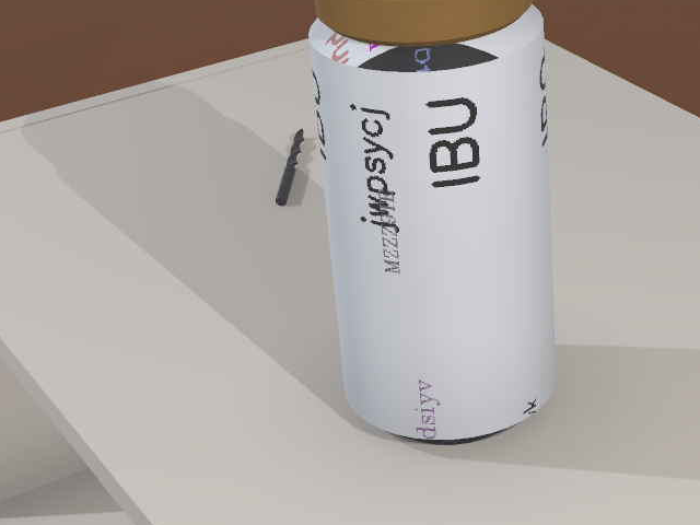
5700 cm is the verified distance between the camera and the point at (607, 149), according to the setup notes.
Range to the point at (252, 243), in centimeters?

62.7 cm

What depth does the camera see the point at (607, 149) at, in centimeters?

Roughly 67 cm. The 5700 cm figure must have the wrong number or unit.

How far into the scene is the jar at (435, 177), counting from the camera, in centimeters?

46 cm

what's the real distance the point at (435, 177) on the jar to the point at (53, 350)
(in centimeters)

17 cm

